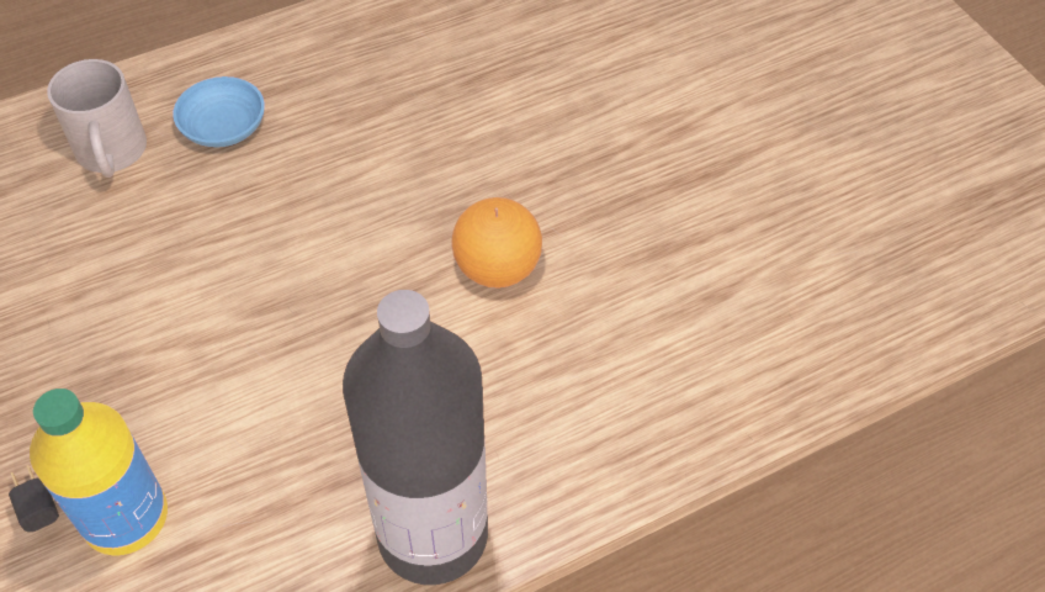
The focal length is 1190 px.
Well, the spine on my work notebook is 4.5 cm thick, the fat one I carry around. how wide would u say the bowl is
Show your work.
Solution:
Distance ≈ 117.3 cm
Edges: (174, 111), (263, 111)
Apparent size = 263 − 174 = 89 px
Real size = distance × apparent size / focal length = 117.3 × 89 / 1190 = 8.8 cm
